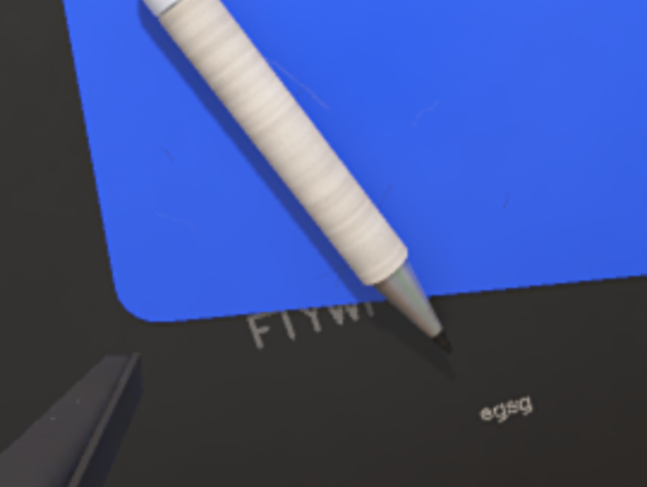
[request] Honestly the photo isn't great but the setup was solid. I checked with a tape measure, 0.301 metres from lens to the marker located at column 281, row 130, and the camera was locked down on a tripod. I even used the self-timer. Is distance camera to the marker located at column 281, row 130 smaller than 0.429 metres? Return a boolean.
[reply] true
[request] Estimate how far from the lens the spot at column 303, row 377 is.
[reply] 0.364 metres
